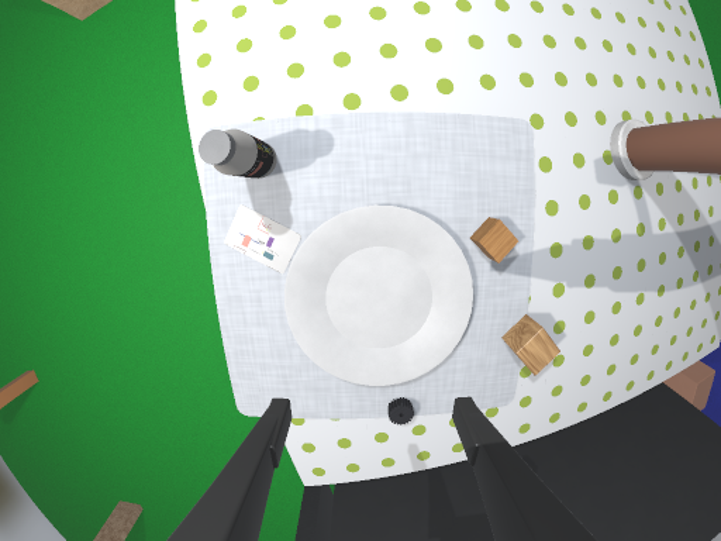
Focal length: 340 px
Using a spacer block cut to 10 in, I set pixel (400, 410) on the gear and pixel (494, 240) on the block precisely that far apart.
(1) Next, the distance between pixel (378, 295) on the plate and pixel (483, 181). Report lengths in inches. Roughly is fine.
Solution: 7 in.
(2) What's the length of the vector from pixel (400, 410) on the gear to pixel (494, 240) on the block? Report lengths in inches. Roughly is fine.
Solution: 10 in.
